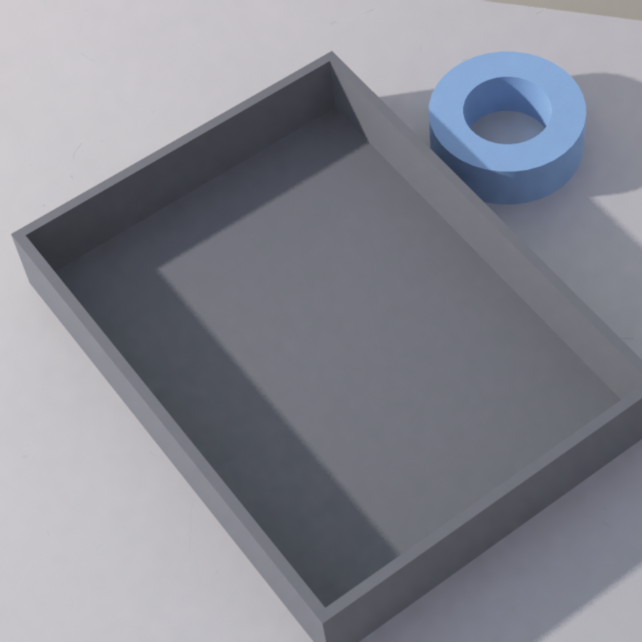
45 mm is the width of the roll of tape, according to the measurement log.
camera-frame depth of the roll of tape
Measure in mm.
~524 mm.
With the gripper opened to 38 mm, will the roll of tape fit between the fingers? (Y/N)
N.
